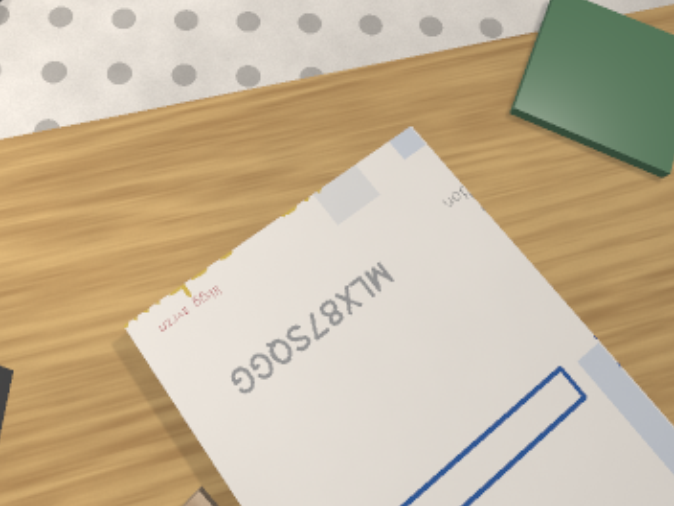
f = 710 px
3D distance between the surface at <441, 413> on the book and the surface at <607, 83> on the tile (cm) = 14.8
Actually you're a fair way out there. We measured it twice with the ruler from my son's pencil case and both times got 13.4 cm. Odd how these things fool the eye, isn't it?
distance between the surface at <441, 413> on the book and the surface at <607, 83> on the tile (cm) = 13.4
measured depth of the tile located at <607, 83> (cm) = 26.1
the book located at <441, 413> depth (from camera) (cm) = 21.6
